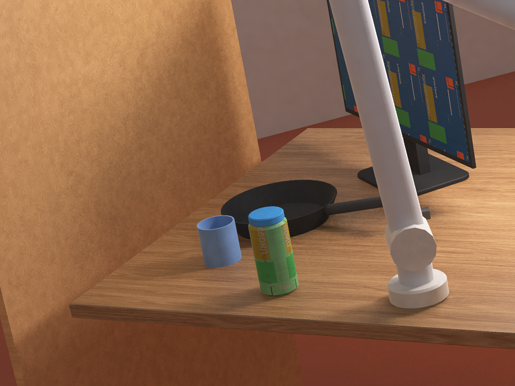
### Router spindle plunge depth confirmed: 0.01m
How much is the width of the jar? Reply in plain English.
That'd be about 0.07m.

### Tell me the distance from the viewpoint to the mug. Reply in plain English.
Estimated at 3.3m.

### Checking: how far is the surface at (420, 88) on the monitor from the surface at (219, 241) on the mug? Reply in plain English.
approx 0.52m

